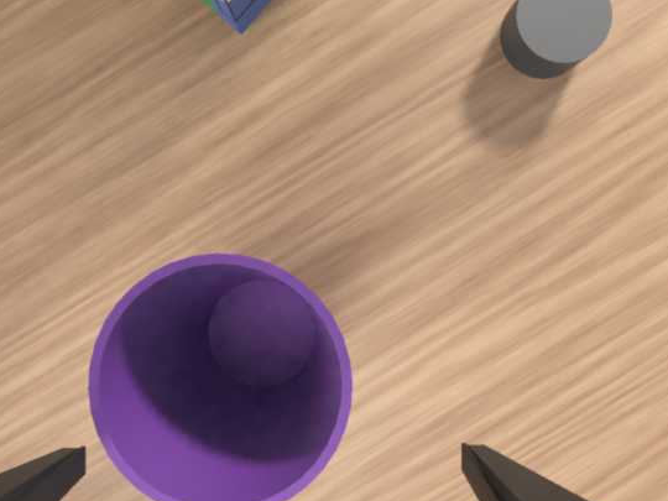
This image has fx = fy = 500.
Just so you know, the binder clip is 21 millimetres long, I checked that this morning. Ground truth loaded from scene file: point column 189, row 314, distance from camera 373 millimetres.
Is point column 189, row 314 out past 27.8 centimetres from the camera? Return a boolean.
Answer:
true
